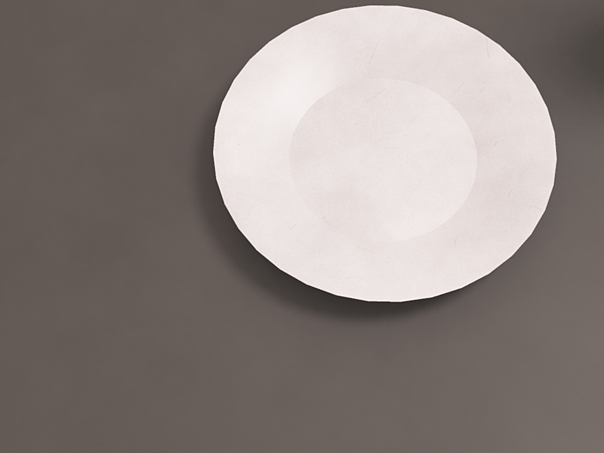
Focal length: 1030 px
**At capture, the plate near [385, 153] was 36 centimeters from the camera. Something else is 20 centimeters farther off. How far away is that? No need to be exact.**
56 centimeters

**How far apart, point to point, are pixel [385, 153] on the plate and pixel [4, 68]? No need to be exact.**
15 centimeters

